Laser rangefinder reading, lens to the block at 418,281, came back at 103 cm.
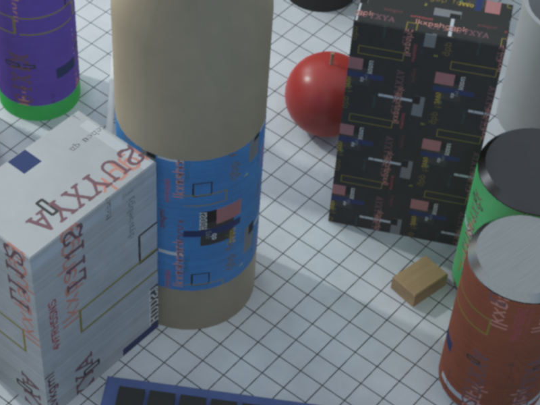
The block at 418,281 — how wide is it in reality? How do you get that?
Depth = 103.0 cm (given)
Edges: (398, 294), (439, 267)
Span in the image = √((439 - 398)² + (294 - 267)²) = 49 px
Focal length ≈ 1410 px
Physical span = depth · span in the image / focal length = 103.0 · 49 / 1410 = 3.6 cm
